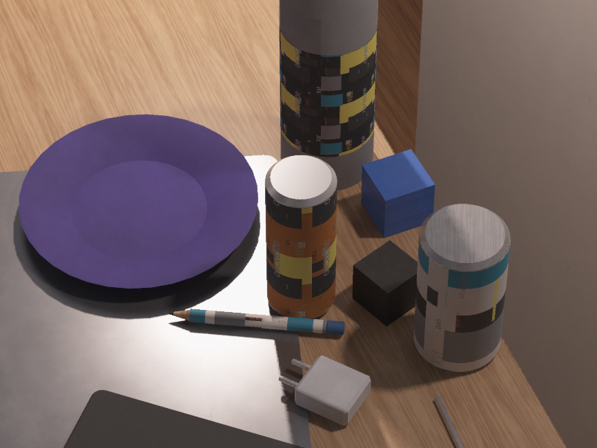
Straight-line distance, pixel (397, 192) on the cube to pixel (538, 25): 1.5 ft.
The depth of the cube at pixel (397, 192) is 5.9 ft.
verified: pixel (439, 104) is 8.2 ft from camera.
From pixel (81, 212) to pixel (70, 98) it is 0.5 ft.
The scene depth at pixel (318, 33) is 5.6 ft.
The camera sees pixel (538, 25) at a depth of 7.1 ft.
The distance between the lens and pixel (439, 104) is 8.2 ft.
